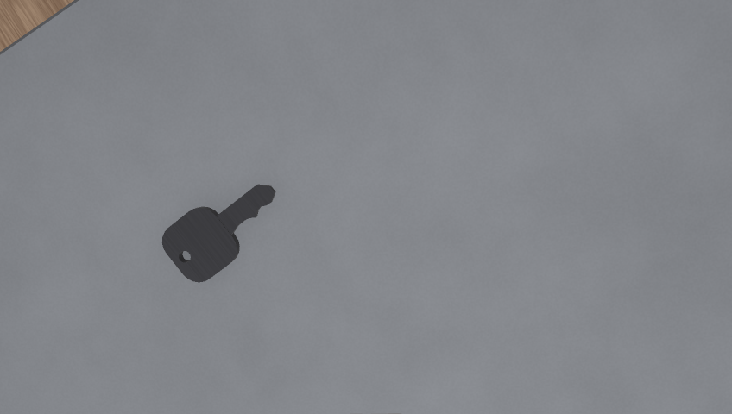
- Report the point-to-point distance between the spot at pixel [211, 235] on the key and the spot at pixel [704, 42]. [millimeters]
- 159 millimeters.
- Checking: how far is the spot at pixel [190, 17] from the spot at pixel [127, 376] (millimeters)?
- 122 millimeters.
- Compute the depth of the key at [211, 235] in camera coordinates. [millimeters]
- 154 millimeters.
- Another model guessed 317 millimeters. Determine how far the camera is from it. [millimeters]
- 154 millimeters.
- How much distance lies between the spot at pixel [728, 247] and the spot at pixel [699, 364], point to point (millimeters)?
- 38 millimeters.
